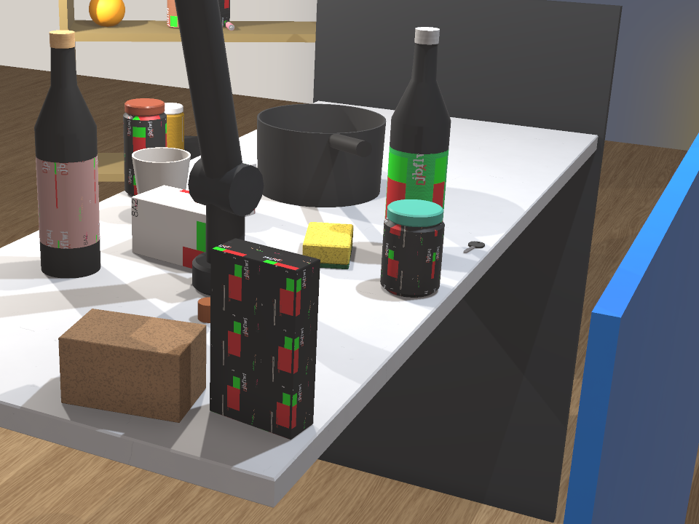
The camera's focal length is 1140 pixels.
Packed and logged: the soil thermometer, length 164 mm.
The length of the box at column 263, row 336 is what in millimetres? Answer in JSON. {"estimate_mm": 173}
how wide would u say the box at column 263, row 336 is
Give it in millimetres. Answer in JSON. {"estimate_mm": 102}
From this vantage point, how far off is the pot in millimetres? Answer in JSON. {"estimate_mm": 1693}
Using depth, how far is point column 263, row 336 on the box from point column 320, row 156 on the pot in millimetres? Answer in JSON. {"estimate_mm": 697}
